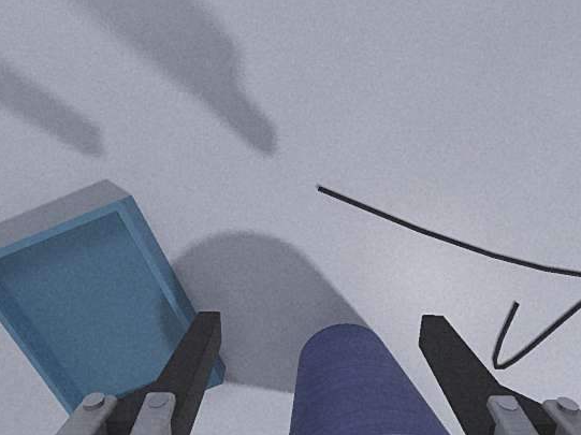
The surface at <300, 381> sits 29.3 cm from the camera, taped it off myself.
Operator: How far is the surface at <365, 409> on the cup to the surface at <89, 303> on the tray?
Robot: 24.3 cm
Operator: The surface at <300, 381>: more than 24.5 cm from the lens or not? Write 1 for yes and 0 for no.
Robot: 1
